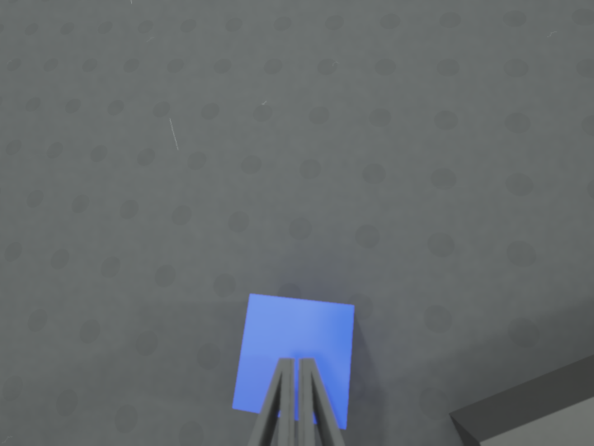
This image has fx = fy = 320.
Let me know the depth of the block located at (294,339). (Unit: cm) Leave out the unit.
10.4
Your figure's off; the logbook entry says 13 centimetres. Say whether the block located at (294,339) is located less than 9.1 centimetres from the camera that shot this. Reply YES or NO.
NO.
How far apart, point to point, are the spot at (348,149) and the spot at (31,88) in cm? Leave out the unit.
26.8
